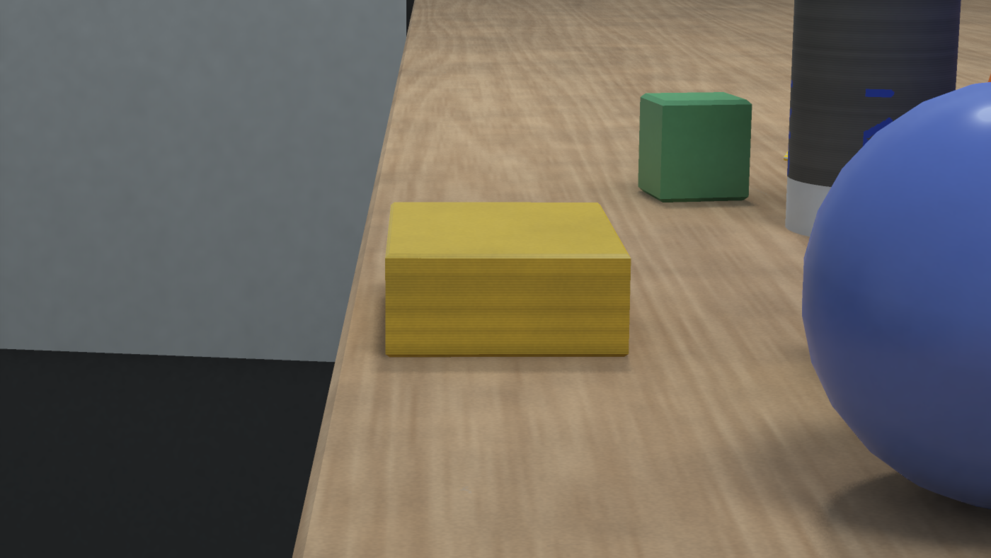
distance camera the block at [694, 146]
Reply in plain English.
Close to 56.6 centimetres.
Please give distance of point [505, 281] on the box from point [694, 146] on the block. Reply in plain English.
Roughly 20.7 centimetres in a straight line.
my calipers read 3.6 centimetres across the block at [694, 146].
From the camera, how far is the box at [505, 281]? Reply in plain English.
37.6 centimetres.
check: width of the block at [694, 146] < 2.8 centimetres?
No.
